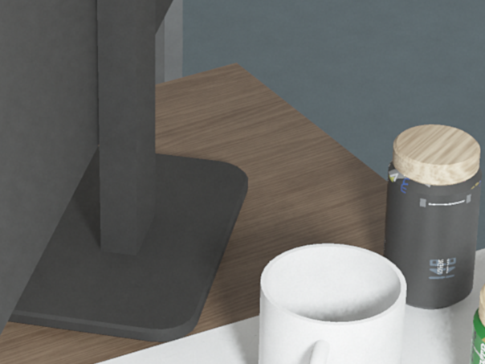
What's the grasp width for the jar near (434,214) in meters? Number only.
0.06
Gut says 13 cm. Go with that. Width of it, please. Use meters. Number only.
0.06
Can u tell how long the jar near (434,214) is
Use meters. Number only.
0.12
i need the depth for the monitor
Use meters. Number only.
1.32
